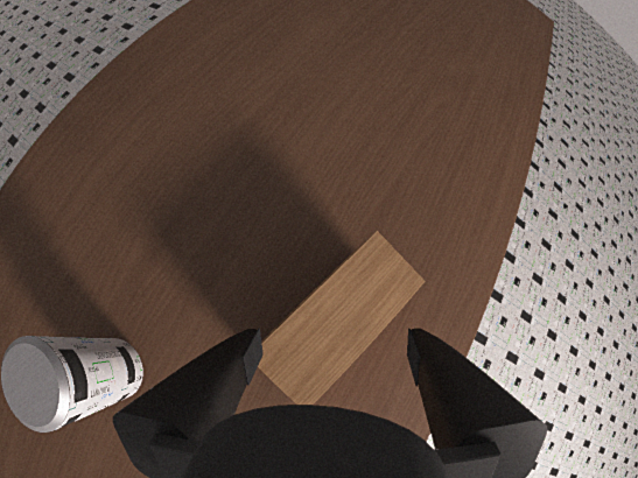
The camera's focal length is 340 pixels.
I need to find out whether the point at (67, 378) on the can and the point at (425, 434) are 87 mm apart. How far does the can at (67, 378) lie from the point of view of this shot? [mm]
131 mm.

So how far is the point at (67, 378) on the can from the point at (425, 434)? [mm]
298 mm.

